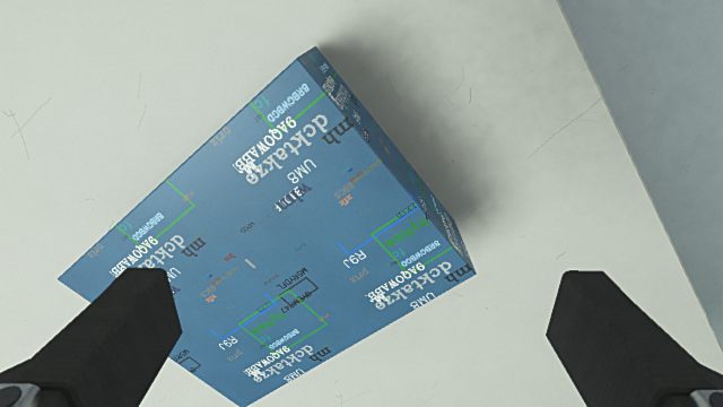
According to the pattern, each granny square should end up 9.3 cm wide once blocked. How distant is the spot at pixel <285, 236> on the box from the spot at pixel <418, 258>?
I get 7.5 cm.
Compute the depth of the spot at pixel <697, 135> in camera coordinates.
104 cm from the camera.
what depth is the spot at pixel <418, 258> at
That's 21.2 cm.
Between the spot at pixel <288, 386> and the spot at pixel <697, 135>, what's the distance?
Estimated: 126 cm.
